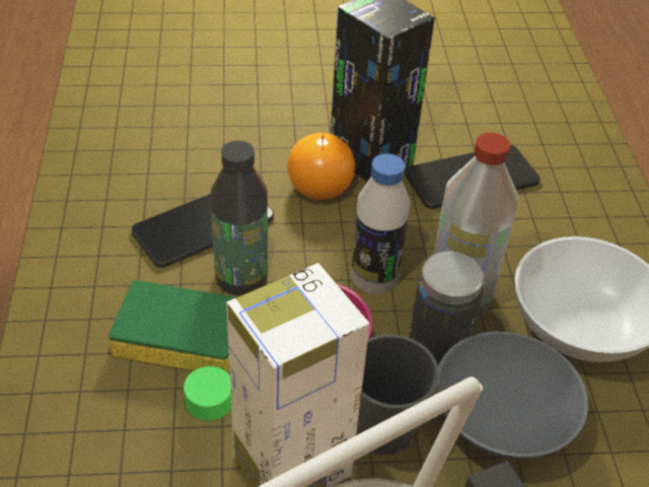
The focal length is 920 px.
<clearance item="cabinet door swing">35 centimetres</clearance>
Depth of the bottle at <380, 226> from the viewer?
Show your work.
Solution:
True size ≈ 4.8 cm
Edges: (356, 221), (406, 226)
Size in pixels = √((406 − 356)² + (226 − 221)²) = 50 px
Distance from the camera = focal length × true size ÷ size in pixels = 920 × 4.8 ÷ 50 = 88.3 cm
